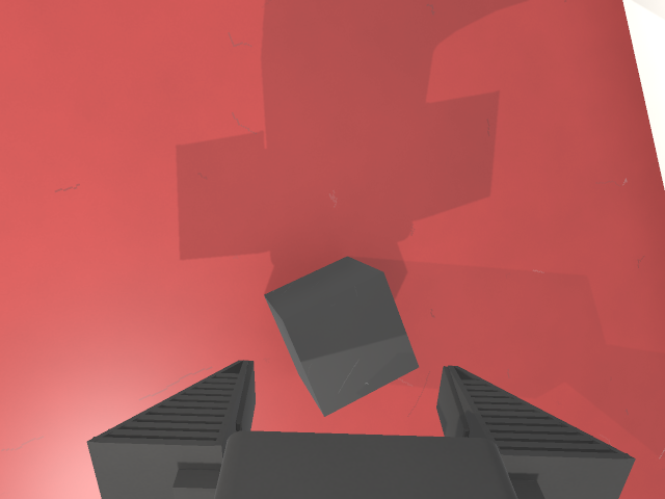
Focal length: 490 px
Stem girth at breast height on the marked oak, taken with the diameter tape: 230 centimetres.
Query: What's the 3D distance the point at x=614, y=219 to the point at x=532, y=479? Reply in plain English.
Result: A string stretched from the point at x=614, y=219 to the point at x=532, y=479 would measure 20 centimetres.
